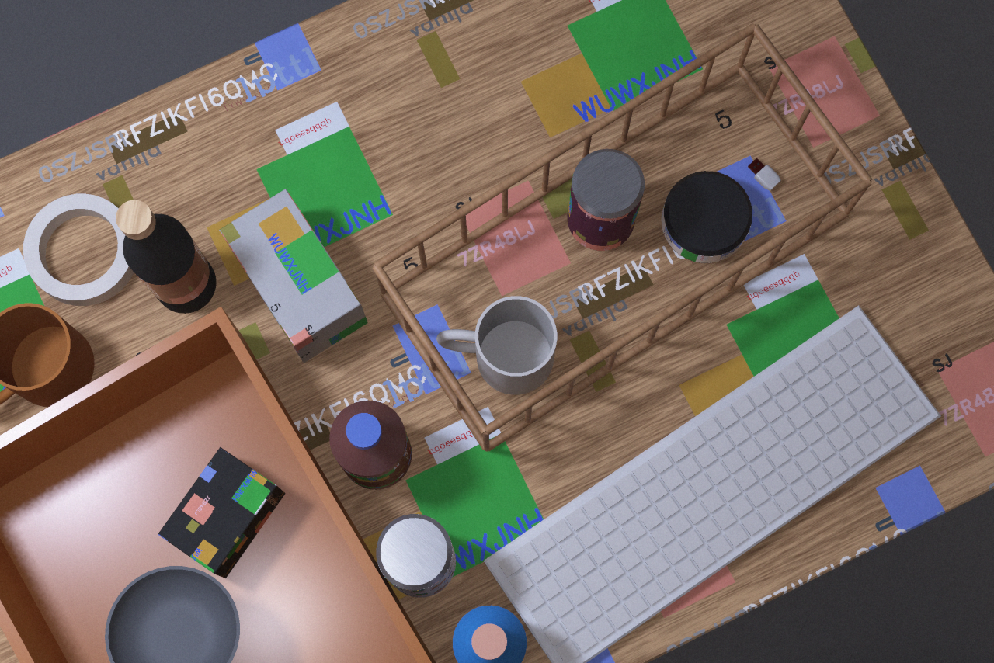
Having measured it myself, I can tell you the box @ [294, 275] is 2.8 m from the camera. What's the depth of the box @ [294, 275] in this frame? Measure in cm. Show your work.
Distance from the camera = 280.0 cm, as given
No estimate is needed, so the answer is 280.0 cm.
